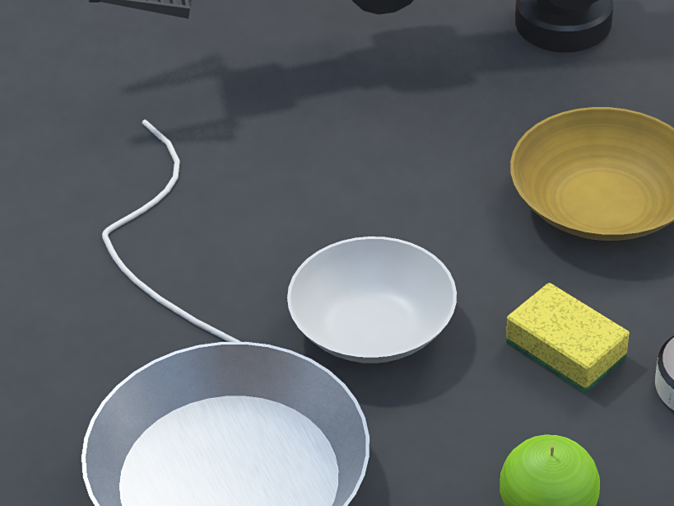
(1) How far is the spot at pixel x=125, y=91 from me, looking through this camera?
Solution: 2m
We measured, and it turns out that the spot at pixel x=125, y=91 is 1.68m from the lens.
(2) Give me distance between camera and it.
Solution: 1.68m
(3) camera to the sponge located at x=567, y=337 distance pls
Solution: 1.41m
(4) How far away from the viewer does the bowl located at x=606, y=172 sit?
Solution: 1.58m
